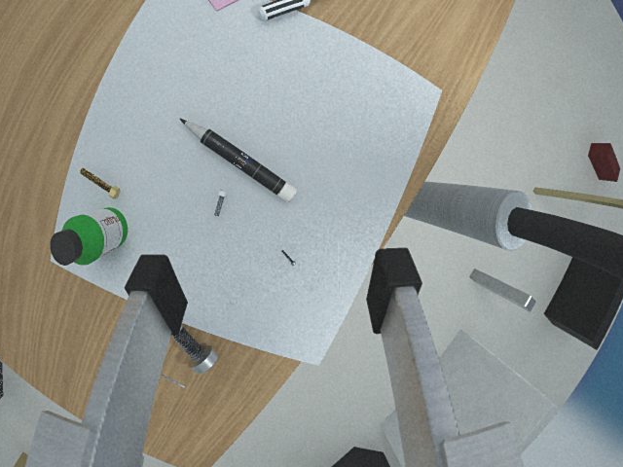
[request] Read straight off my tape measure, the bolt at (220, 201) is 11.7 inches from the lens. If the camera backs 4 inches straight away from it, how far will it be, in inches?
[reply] 15.7
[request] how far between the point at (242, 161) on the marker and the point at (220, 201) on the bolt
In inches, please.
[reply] 1.9
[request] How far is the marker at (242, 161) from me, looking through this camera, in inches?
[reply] 11.2
